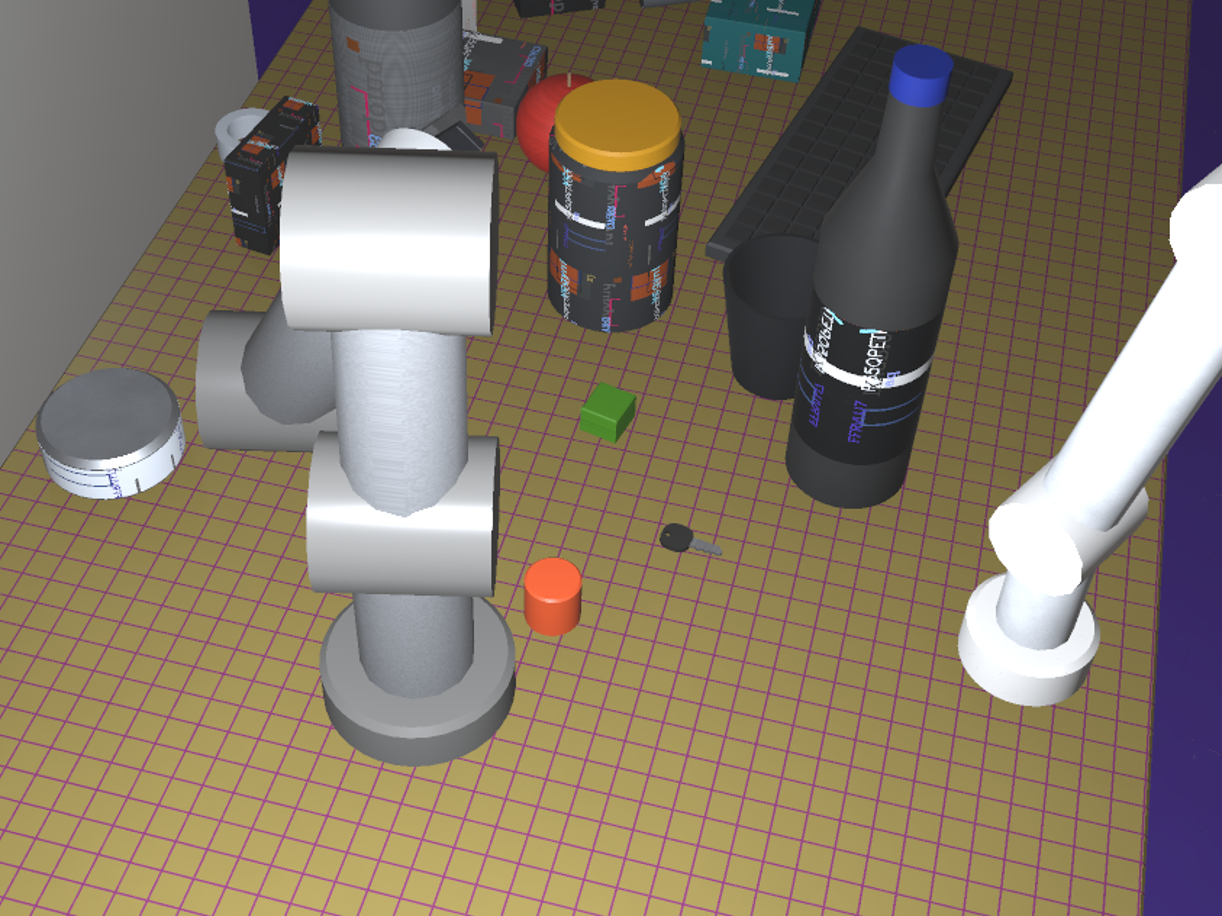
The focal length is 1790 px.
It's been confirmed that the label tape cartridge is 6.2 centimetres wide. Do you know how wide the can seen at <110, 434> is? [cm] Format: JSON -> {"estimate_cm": 8.3}
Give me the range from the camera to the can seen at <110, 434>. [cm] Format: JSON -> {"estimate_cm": 106.6}
